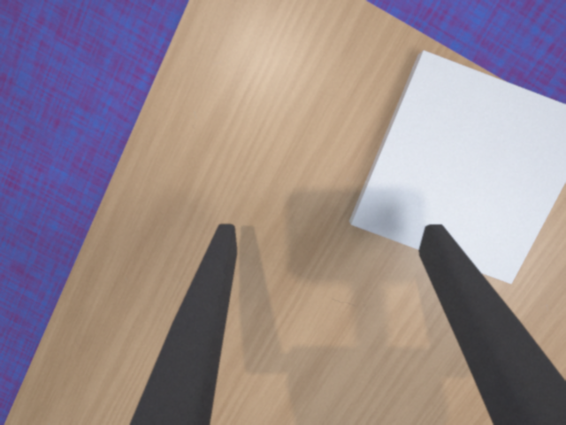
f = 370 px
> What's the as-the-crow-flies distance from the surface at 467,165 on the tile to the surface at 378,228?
about 2 in
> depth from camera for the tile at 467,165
about 6 in
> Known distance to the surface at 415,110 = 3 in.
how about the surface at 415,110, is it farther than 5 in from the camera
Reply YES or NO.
NO
